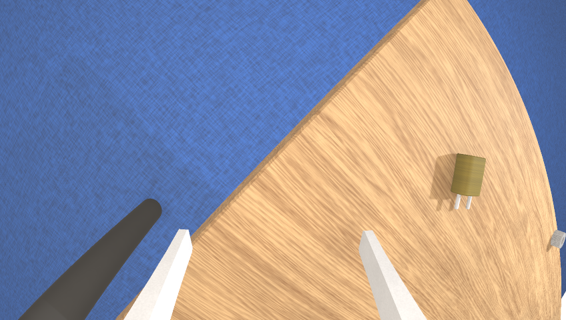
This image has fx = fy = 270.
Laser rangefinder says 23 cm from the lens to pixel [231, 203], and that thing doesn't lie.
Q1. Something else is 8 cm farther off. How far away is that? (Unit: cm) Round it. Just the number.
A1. 31

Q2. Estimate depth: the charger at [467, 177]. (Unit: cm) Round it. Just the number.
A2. 25

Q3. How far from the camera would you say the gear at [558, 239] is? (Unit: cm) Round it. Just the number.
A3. 34

